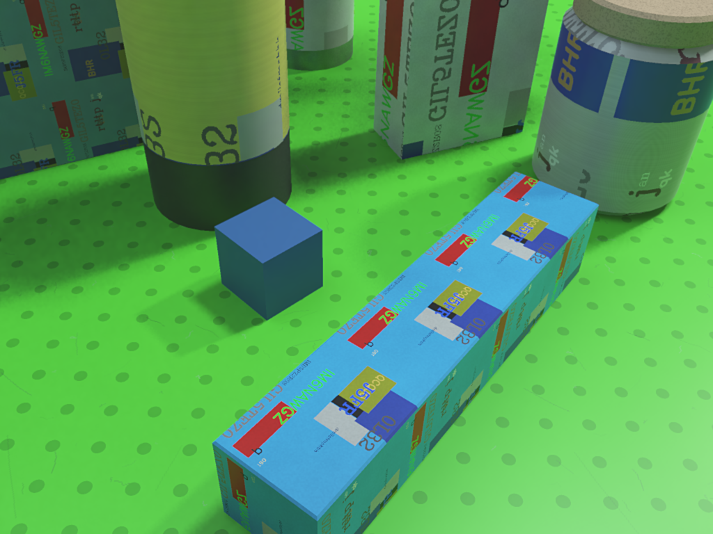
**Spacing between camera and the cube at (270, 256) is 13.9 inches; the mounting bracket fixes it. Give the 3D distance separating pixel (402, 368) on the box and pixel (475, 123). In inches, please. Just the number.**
10.4

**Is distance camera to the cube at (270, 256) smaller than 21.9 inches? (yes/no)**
yes

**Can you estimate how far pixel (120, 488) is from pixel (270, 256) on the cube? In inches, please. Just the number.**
4.9

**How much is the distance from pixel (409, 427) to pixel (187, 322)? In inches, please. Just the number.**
5.8

